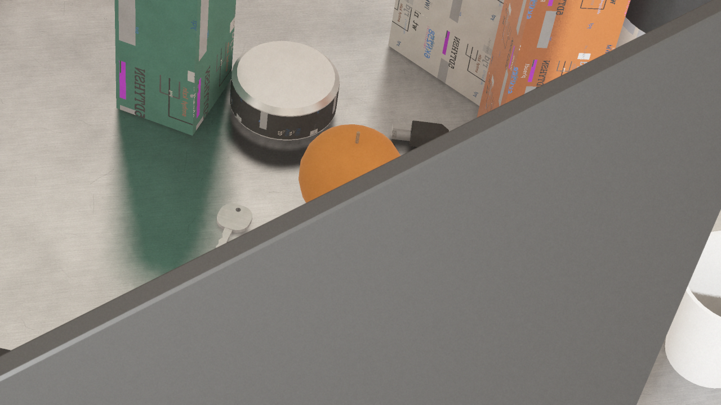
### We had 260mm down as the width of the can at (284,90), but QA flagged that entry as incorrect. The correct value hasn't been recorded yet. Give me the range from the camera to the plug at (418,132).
1172mm

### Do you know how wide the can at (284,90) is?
83mm

